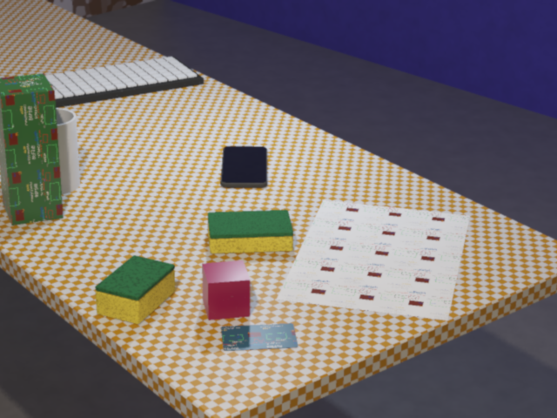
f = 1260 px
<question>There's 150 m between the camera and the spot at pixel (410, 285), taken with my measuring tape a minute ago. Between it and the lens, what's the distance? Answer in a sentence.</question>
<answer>About 1.58 m, going by the photo. Is 150 m a typo?</answer>
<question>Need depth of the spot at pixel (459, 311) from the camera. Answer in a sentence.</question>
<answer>That's 1.52 m.</answer>
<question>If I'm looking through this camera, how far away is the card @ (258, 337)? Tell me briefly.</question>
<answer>Roughly 1.46 m from the viewpoint.</answer>
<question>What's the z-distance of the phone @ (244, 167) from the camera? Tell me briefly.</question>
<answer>1.89 m, roughly.</answer>
